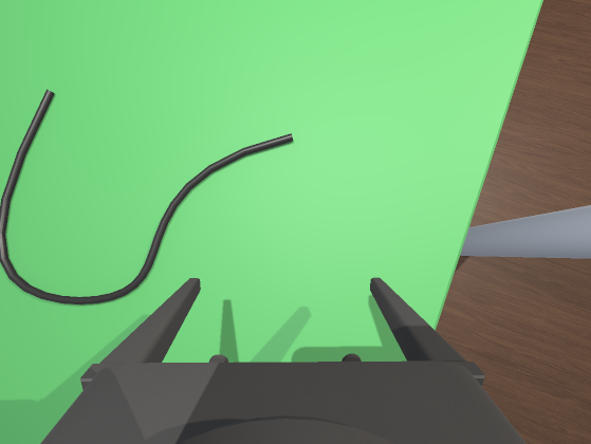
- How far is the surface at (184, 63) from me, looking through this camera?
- It's 20.1 centimeters away.
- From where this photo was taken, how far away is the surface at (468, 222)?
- Looks like 17 centimeters.
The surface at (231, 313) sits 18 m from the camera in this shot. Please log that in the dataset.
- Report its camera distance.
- It looks closer to 17.9 centimeters, so I'd double-check that 18 m.
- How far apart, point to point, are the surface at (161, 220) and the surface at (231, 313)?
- It comes to 7.5 centimeters.
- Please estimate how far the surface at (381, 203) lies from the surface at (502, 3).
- Somewhere around 14.5 centimeters.
